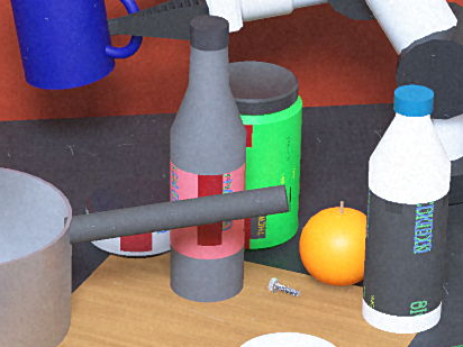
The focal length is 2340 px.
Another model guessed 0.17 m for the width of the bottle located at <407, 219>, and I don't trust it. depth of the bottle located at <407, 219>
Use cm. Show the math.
Physical size ≈ 6.1 cm
Edges: (368, 207), (447, 211)
Size in pixels = √((447 - 368)² + (211 - 207)²) = 79 px
Depth = focal length × physical size / size in pixels = 2340 × 6.1 / 79 = 180.7 cm
